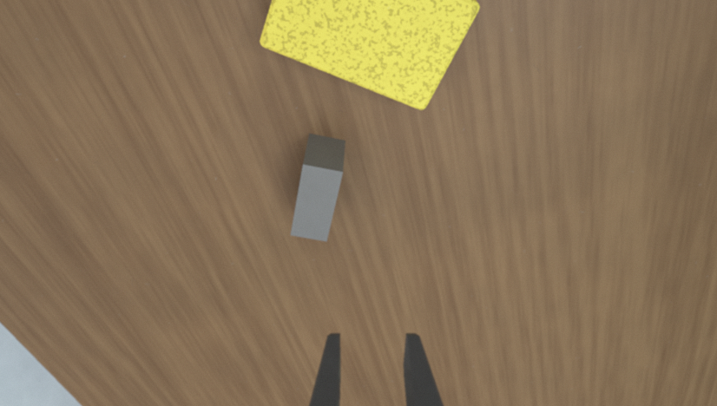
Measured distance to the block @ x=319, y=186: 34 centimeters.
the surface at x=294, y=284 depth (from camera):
45.6 centimeters
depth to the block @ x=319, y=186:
34 centimeters
